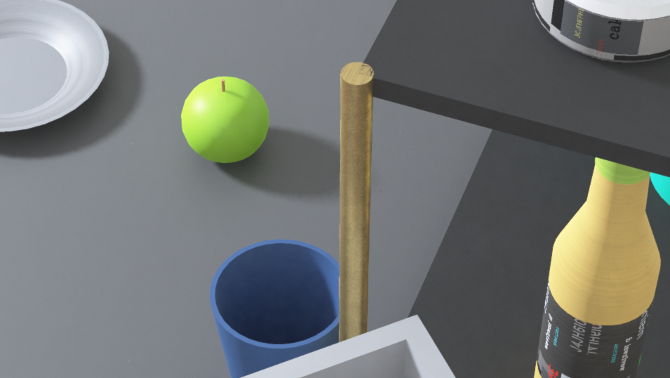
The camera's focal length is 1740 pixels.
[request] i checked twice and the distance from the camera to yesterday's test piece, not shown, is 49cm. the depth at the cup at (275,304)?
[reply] About 106.7cm.
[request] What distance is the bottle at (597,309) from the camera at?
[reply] About 95.2cm.
